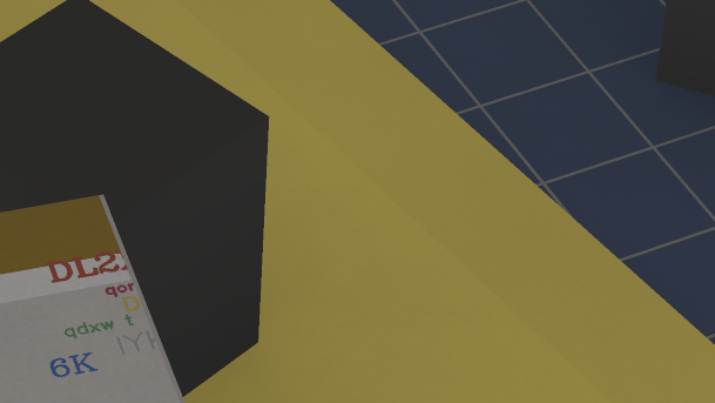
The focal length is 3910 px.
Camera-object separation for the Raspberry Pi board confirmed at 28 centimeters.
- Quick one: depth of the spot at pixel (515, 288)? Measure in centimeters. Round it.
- about 59 centimeters
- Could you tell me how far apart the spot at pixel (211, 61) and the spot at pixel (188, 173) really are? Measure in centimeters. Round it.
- about 9 centimeters
